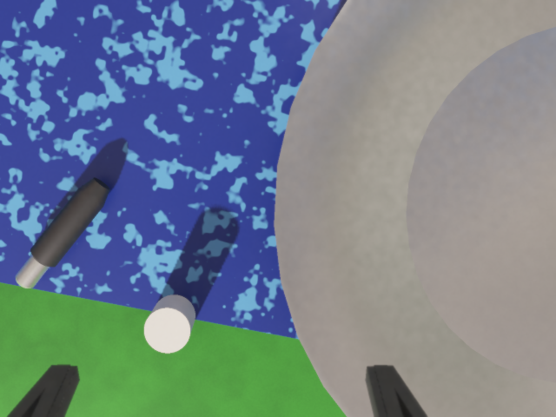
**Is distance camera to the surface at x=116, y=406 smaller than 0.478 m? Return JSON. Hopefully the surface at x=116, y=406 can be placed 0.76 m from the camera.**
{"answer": true}

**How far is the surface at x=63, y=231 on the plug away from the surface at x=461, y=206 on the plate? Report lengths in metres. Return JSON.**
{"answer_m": 0.161}

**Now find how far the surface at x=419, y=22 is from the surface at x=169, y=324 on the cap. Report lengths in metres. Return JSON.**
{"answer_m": 0.151}

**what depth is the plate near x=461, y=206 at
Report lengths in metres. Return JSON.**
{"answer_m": 0.242}

